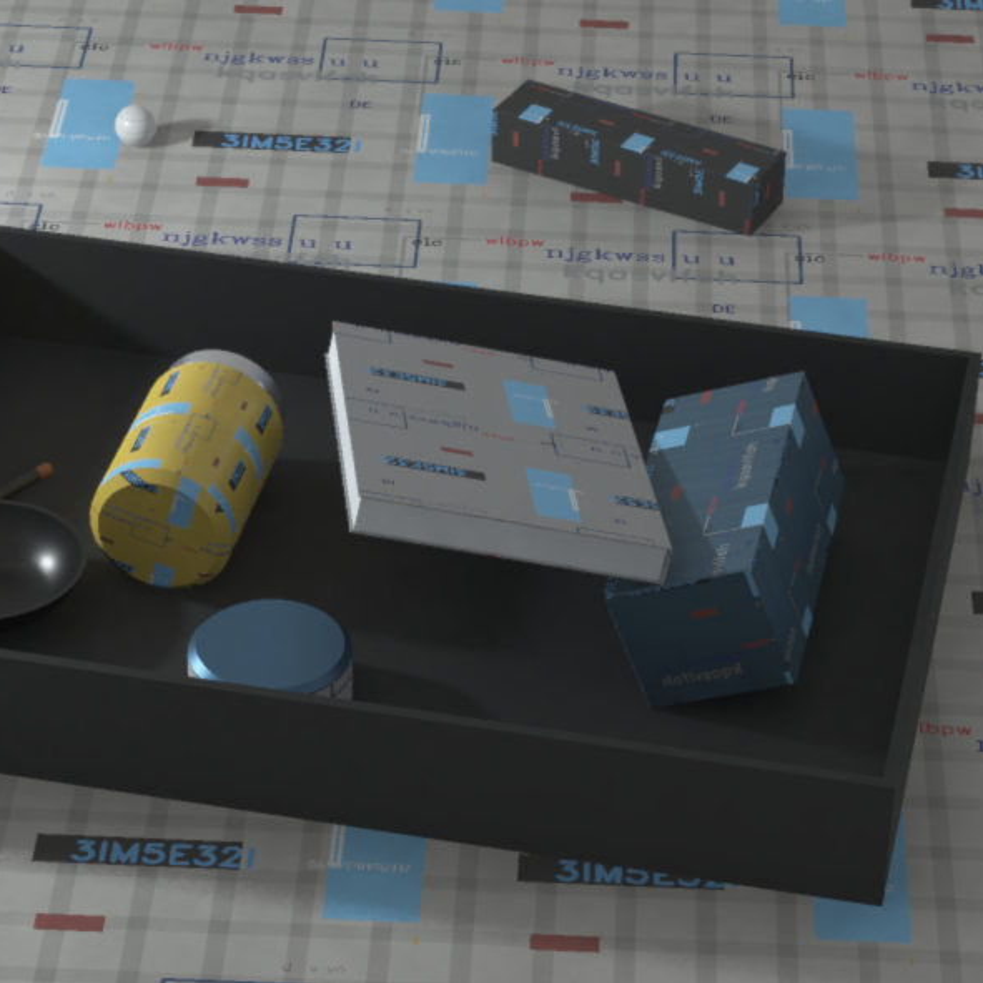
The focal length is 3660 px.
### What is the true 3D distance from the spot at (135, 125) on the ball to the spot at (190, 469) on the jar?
0.49 metres or so.

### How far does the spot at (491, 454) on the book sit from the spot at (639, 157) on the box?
0.46 metres

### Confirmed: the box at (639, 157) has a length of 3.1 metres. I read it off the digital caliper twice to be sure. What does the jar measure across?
0.08 metres wide.

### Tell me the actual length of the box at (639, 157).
Roughly 0.2 metres. The 3.1 metres figure must have the wrong number or unit.

